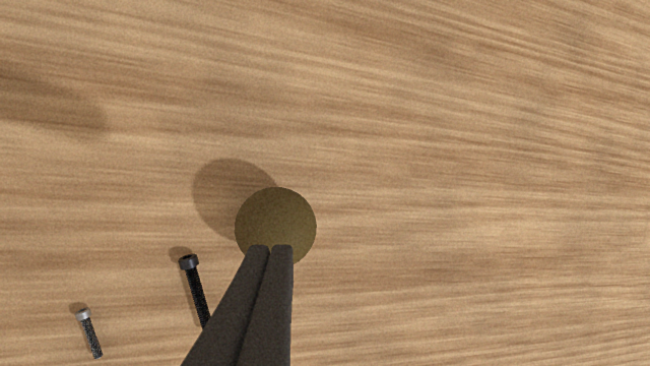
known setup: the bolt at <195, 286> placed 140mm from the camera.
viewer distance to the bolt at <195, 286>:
140mm
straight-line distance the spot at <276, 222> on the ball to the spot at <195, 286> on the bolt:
43mm
